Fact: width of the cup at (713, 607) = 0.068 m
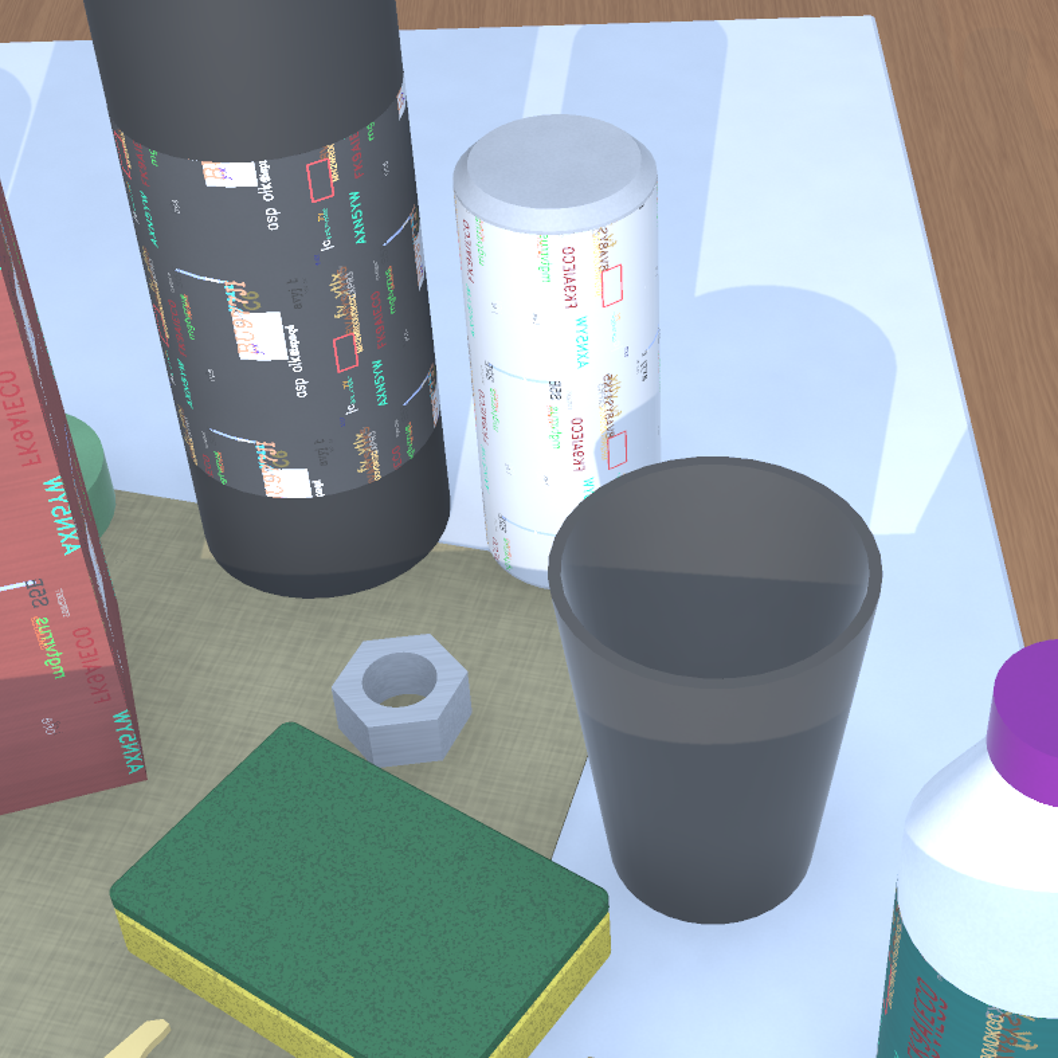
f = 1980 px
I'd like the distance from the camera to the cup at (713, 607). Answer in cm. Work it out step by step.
Actual size ≈ 6.8 cm (given)
Opposite edges: (565, 650), (847, 723)
Size in pixels = √((847 − 565)² + (723 − 650)²) = 291 px
Depth = focal length × actual size ÷ size in pixels = 1980 × 6.8 ÷ 291 = 46.3 cm
